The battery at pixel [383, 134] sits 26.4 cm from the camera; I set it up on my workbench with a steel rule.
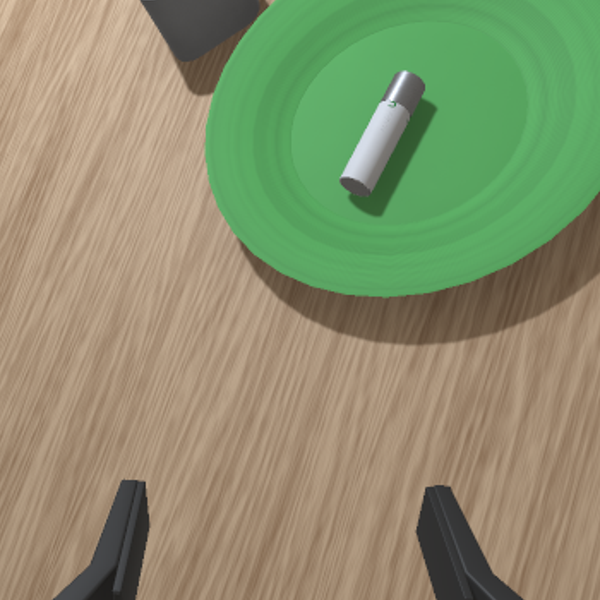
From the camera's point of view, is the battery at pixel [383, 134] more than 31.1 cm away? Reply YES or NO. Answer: NO
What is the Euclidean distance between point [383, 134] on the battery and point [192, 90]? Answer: 11.6 cm
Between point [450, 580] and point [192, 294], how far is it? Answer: 19.9 cm
